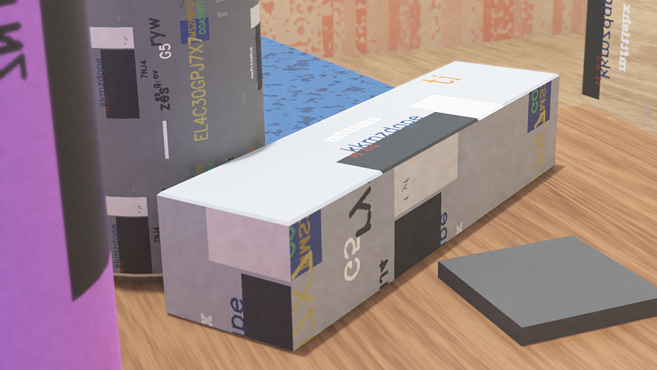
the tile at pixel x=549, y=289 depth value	331 mm.
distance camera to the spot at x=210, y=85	337 mm.
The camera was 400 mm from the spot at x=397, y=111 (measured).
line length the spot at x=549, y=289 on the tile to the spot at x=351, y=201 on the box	67 mm.
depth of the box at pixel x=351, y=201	325 mm.
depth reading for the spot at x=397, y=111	400 mm.
